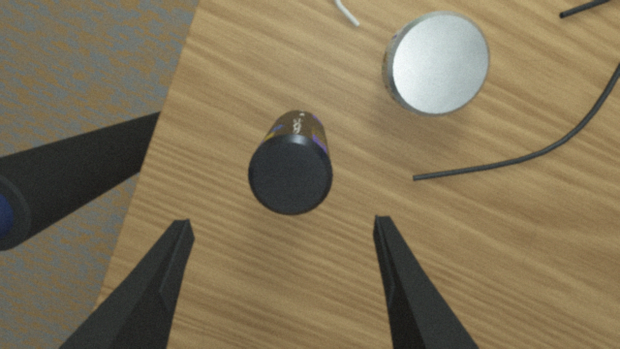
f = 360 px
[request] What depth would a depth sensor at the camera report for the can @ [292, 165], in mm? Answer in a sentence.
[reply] The range from the camera to the can @ [292, 165] is 214 millimeters.
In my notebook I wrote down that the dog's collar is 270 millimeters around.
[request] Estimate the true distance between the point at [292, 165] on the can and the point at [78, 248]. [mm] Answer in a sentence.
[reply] The point at [292, 165] on the can and the point at [78, 248] are 1194 millimeters apart.
